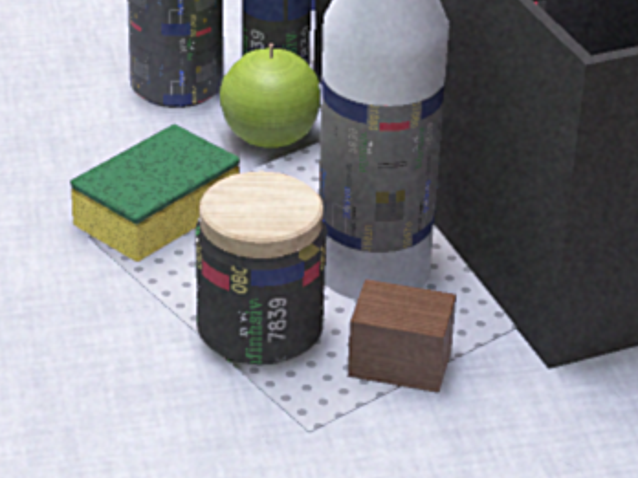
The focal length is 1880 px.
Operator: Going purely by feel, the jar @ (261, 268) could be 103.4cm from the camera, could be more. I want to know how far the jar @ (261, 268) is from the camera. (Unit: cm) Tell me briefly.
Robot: The depth at the jar @ (261, 268) is 111.4cm.
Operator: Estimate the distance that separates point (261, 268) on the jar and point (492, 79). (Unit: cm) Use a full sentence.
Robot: The direct distance between point (261, 268) on the jar and point (492, 79) works out to 18.7cm.
